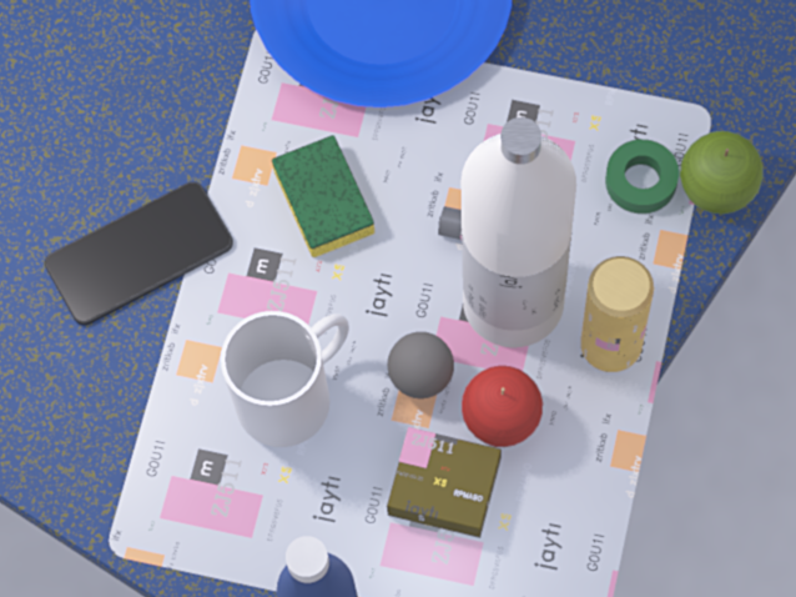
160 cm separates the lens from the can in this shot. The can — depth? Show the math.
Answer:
Depth ~ 160.0 cm, as given
Answer: 160.0 cm
